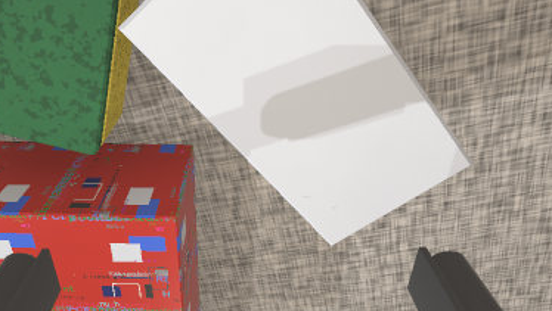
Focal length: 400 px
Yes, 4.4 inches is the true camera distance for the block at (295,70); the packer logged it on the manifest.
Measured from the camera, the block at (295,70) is 4.4 inches away.
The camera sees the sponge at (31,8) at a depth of 5 inches.
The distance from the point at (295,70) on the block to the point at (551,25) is 5.4 inches.
